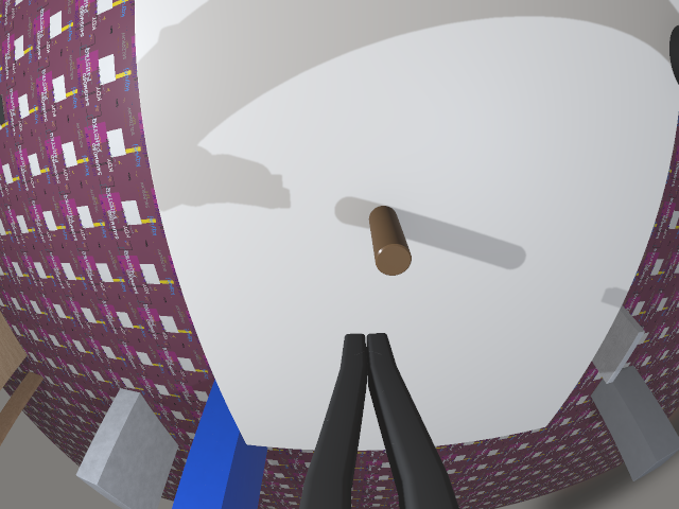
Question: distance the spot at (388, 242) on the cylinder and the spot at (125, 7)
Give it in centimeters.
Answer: roughly 125.7cm

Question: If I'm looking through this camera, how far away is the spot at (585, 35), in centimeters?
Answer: 19.4cm or so.

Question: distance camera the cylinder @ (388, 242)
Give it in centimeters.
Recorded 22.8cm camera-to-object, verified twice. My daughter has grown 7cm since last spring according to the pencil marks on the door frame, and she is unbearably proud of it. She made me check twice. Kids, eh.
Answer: 22.8cm, going by the figure you gave.

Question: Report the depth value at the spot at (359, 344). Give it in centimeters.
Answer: 14.2cm.

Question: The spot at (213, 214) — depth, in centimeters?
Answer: Depth: 30cm.

